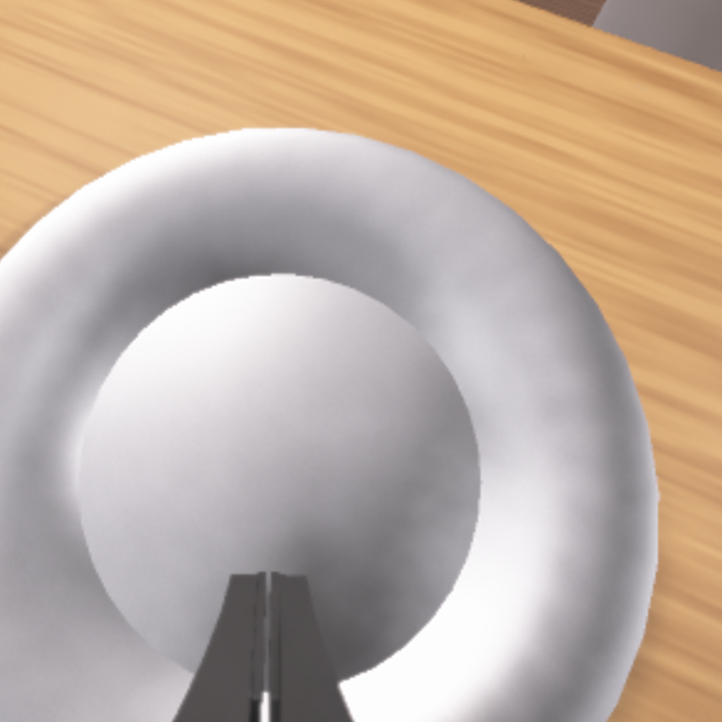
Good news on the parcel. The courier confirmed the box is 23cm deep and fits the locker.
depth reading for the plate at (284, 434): 21.7cm
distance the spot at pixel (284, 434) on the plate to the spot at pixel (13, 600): 7.8cm
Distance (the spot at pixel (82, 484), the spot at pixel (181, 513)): 2.8cm
